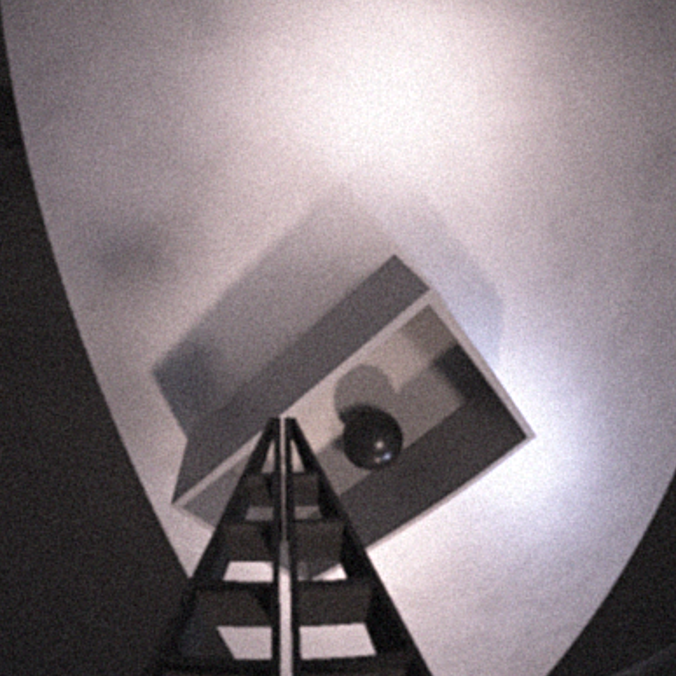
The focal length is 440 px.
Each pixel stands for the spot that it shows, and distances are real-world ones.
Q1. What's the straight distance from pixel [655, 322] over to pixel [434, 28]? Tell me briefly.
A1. approx 28.7 cm

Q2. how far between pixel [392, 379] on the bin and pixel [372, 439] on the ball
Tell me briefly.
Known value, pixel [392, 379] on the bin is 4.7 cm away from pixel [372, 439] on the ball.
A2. It comes to 4.7 cm.

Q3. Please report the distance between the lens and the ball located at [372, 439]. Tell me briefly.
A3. The depth is 26.9 cm.

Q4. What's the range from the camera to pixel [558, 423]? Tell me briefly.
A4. 34 cm from the camera.

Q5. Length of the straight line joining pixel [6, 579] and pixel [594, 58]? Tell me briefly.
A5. I get 237.9 cm.

